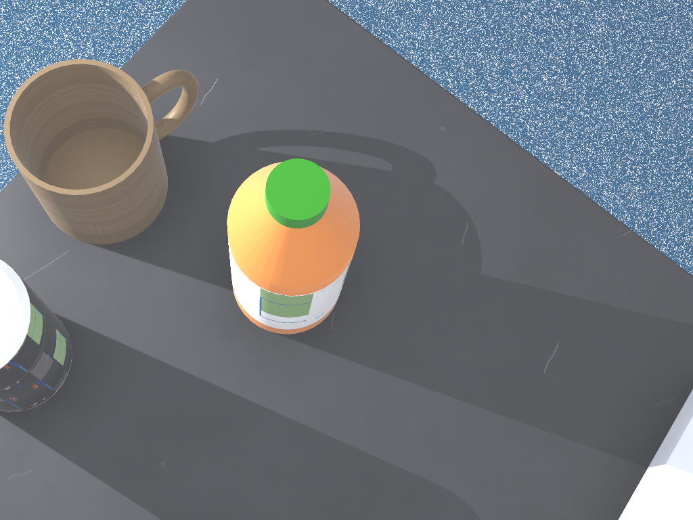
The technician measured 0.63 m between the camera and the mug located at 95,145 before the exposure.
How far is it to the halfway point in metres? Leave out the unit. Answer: 0.315
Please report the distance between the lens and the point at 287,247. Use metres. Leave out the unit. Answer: 0.479
